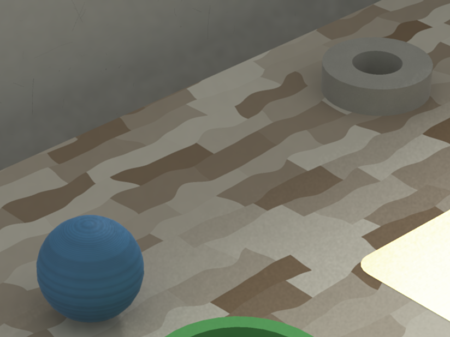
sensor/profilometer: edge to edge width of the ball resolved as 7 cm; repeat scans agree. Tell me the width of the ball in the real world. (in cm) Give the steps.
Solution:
Actual size ~ 7.0 cm (your figure)
So the width is 7.0 cm.
